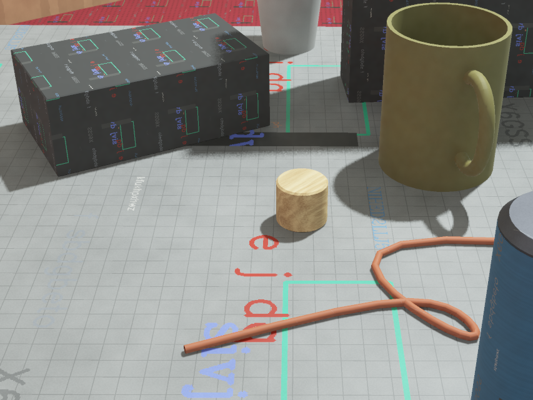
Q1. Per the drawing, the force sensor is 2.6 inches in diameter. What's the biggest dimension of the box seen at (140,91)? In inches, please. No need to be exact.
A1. 8 inches

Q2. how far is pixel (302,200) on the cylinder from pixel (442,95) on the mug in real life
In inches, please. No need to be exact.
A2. 5 inches

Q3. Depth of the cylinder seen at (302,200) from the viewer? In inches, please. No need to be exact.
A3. 23 inches

